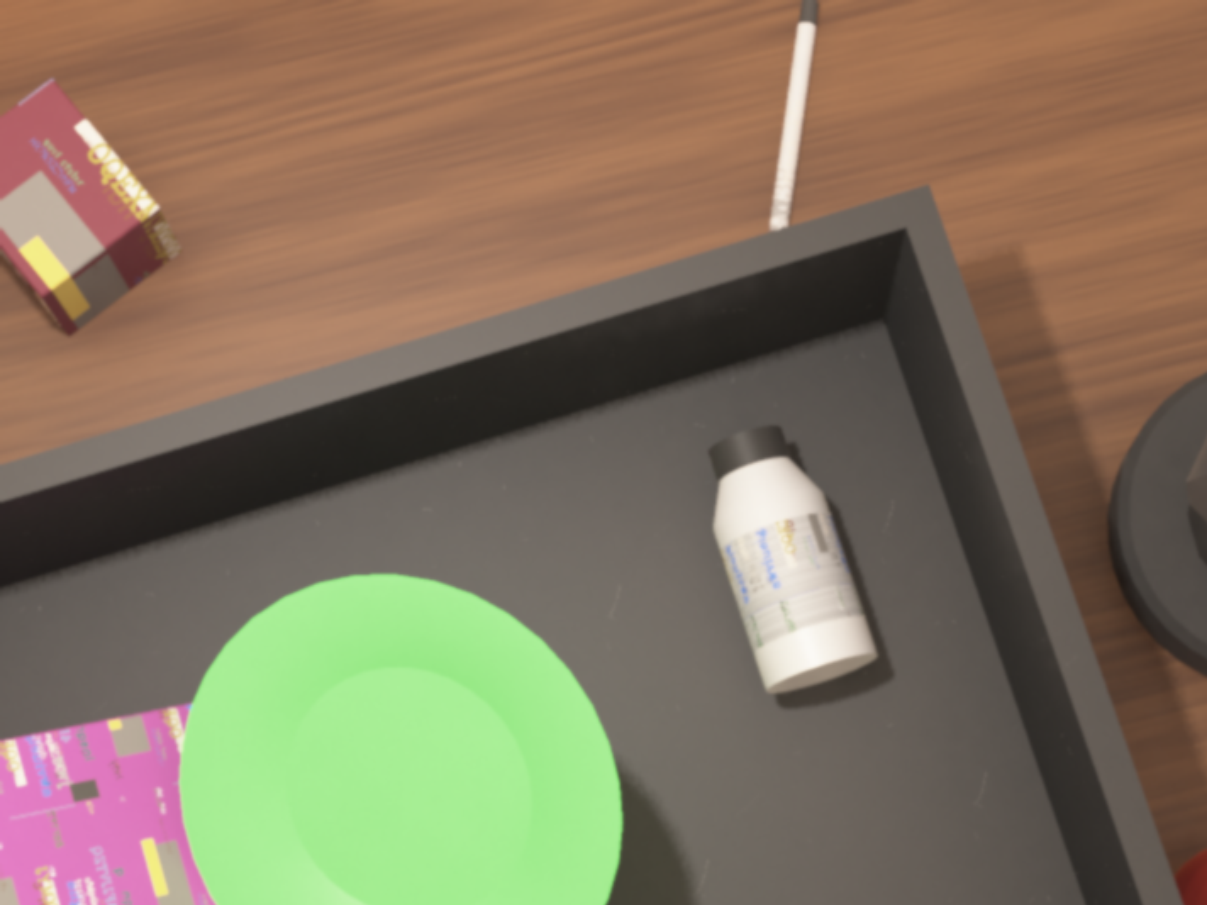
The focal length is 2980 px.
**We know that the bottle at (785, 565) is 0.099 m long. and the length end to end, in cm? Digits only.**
9.9

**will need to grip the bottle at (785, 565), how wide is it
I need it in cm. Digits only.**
4.4

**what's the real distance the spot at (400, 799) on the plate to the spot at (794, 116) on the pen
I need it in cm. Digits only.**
33.3

